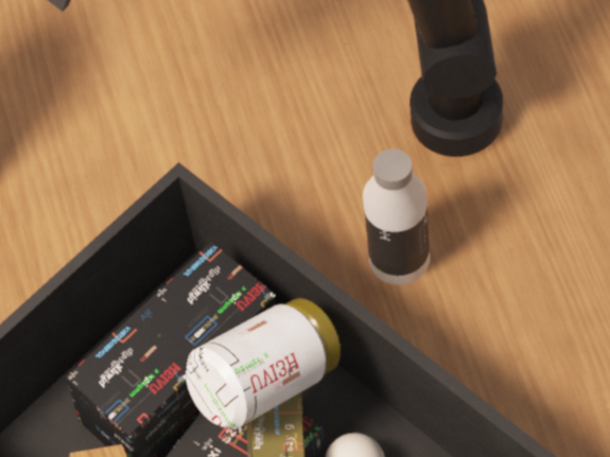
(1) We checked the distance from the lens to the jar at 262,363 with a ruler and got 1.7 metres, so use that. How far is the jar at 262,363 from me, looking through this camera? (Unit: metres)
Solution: 1.7
